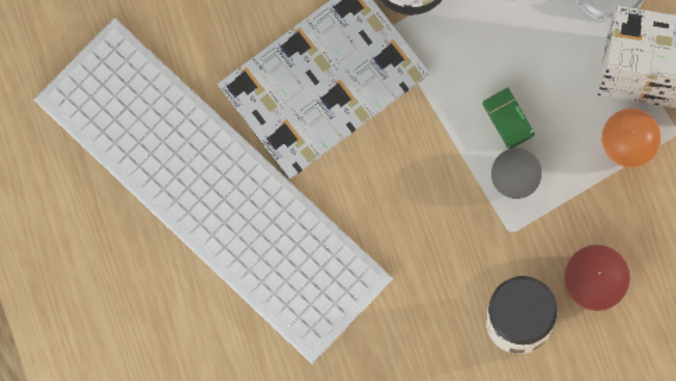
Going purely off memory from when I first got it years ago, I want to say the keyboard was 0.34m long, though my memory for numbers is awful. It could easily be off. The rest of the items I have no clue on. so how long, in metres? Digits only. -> 0.43
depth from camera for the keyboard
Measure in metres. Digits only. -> 2.95
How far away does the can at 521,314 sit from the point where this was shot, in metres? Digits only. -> 2.83
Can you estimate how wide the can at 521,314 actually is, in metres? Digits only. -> 0.07
